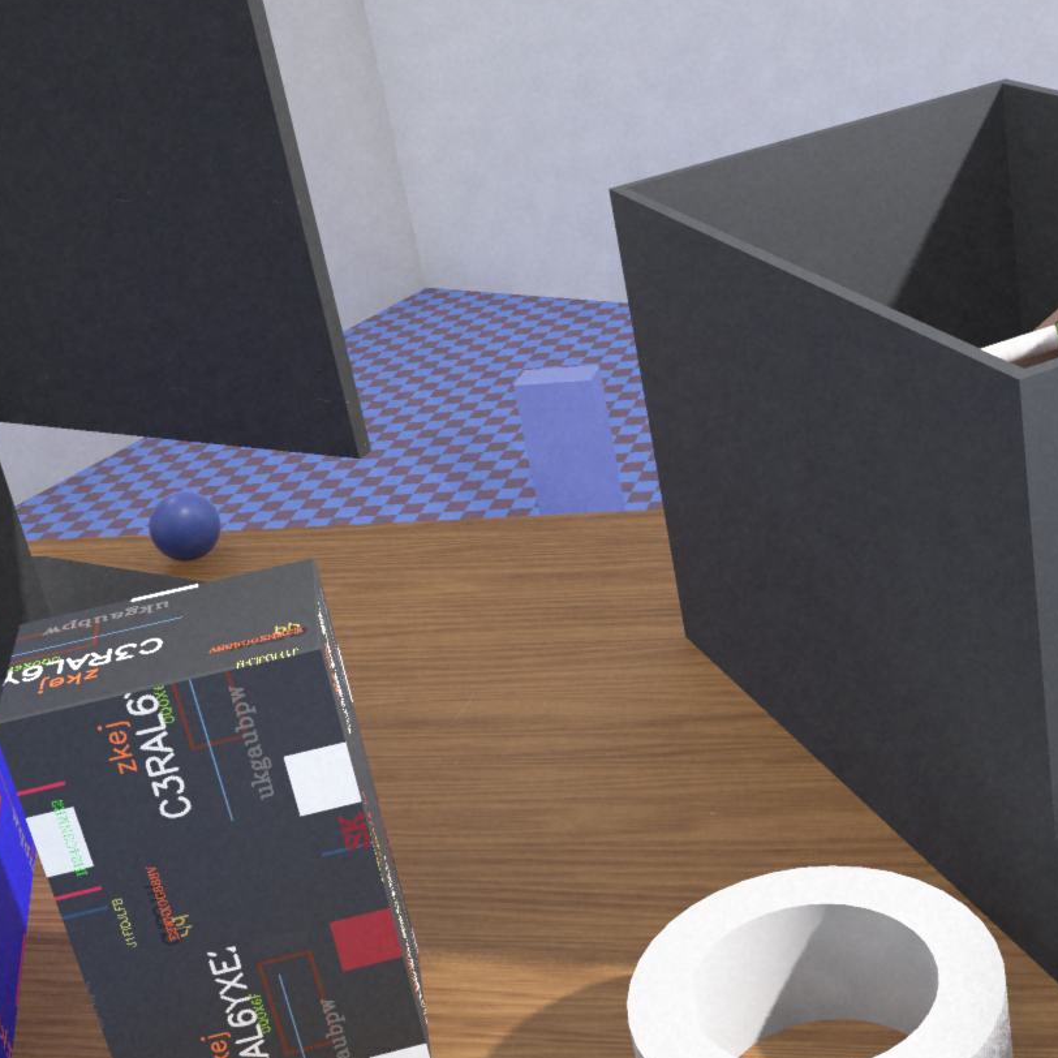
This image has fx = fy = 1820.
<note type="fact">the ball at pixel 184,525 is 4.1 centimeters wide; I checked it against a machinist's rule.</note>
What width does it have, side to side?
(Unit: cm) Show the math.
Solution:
Real size ≈ 4.1 cm (from the question)
So the width is 4.1 cm.
